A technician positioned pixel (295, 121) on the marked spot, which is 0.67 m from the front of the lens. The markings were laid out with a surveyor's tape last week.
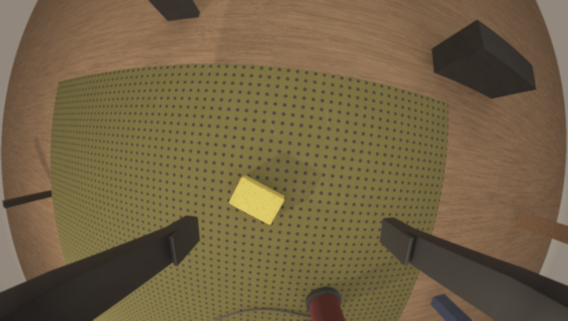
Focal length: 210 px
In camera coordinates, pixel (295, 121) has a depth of 0.67 m.
